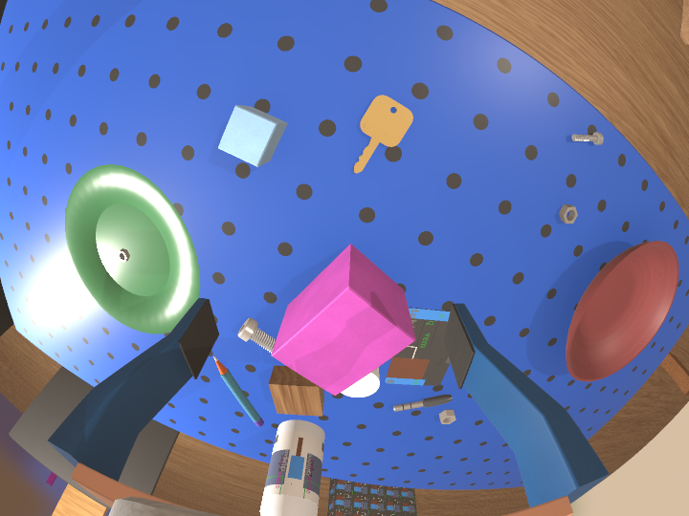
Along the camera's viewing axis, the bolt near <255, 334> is 0.225 m out.
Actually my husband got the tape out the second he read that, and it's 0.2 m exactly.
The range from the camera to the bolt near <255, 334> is 0.2 m.
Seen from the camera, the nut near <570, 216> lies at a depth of 0.163 m.
